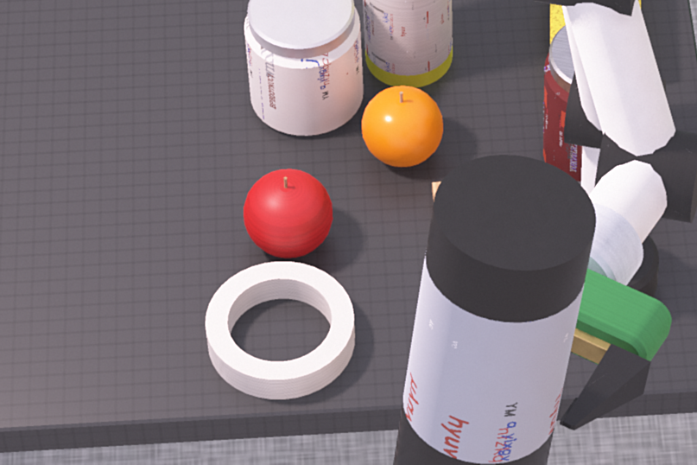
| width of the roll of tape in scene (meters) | 0.11 |
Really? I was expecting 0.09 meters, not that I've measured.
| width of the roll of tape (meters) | 0.11 |
